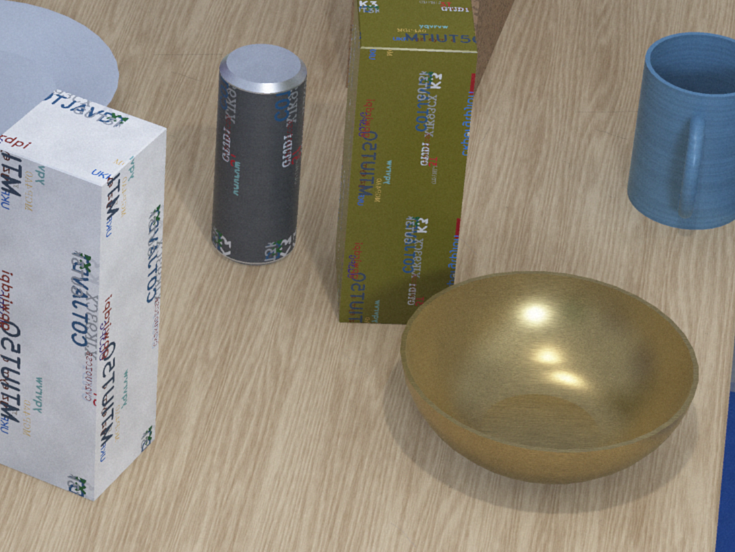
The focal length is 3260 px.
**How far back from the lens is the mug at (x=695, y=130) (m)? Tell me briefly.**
The mug at (x=695, y=130) sits about 2.03 metres away.

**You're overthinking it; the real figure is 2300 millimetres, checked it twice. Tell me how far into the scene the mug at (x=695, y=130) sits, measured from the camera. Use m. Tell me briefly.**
You said it's 2.3 metres.

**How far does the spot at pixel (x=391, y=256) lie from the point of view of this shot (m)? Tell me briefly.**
2.22 metres.

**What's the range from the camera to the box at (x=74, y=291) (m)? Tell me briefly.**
1.99 metres.

